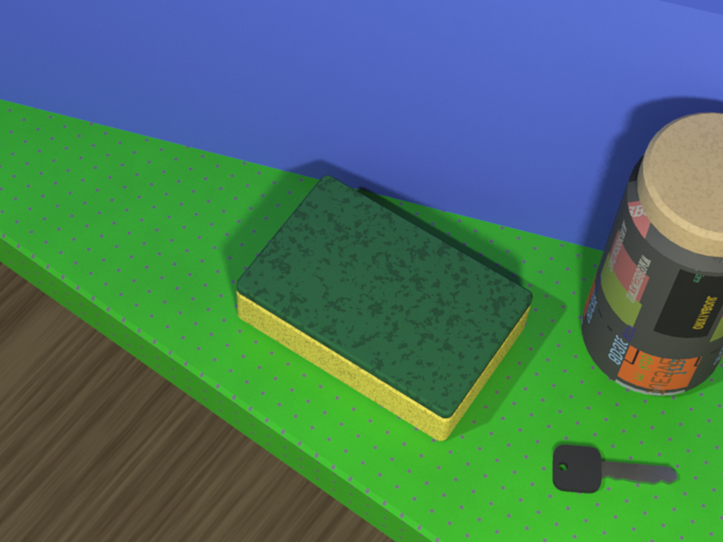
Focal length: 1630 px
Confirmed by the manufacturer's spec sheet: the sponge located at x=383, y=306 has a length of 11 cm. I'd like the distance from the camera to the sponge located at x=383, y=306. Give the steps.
Real span ≈ 11.0 cm (your figure)
Edges: (273, 236), (492, 371)
Apparent span = sqrt((492 - 273)^2 + (371 - 236)^2) = 257 px
Distance = focal length * real span / apparent span = 1630 * 11.0 / 257 = 69.8 cm
